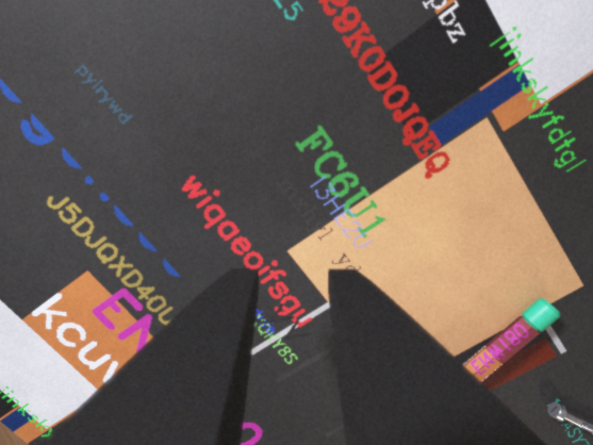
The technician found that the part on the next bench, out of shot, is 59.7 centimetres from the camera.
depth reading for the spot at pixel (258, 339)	14.9 centimetres.
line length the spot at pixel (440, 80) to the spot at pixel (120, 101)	9.4 centimetres.
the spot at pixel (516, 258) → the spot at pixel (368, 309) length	8.2 centimetres.
